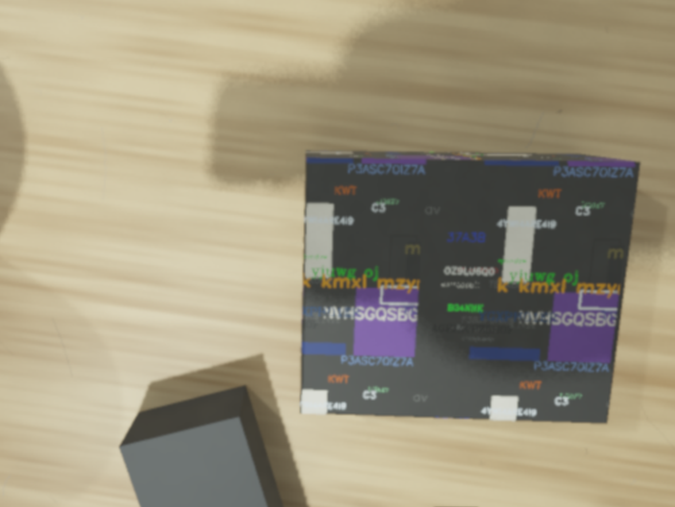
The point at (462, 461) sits 26 centimeters from the camera.
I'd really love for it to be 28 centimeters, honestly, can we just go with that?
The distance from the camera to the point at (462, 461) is 26 centimeters.
